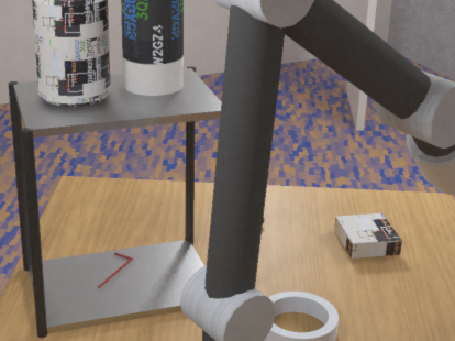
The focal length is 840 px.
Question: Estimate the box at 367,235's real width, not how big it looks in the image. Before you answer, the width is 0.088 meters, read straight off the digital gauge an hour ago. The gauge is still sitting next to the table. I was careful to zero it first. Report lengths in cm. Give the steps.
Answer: Actual size = 8.8 cm, as given
Answer: 8.8 cm
